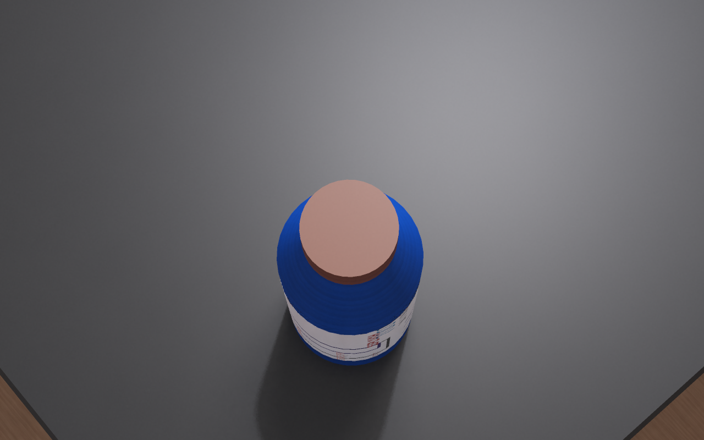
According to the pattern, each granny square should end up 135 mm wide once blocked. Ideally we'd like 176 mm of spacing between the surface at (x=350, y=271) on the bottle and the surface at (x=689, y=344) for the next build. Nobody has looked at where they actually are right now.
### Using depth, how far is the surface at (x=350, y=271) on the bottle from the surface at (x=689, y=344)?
~192 mm

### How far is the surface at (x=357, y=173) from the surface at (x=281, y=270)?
~118 mm

